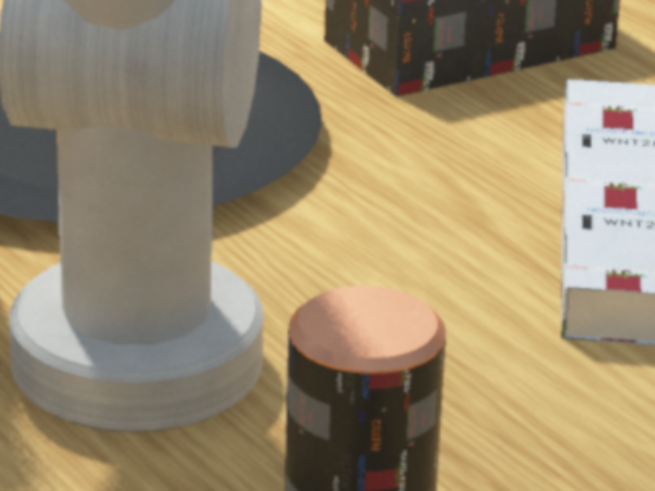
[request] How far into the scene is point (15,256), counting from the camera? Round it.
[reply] 51 inches.
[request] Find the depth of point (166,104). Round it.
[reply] 42 inches.
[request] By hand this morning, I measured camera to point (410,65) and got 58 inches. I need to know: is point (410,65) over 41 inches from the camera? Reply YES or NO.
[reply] YES.
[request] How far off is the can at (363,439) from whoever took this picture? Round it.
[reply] 39 inches.
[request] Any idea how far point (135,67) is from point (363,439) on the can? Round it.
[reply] 8 inches.
